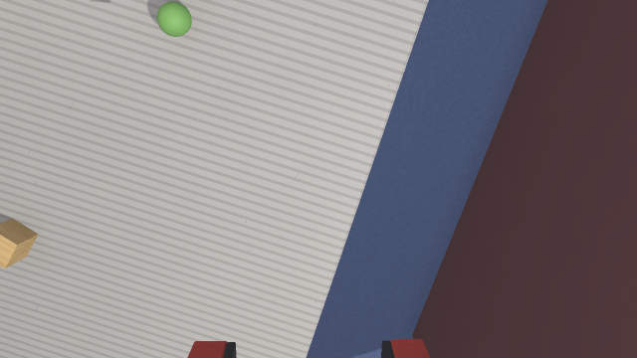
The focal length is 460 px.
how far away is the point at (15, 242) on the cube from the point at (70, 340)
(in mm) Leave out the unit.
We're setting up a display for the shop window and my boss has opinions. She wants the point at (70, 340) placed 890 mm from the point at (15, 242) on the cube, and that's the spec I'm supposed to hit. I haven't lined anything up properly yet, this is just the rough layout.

120

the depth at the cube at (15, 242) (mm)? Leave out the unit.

414

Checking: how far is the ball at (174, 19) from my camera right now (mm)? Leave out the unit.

358

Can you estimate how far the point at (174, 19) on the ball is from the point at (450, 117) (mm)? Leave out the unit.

849

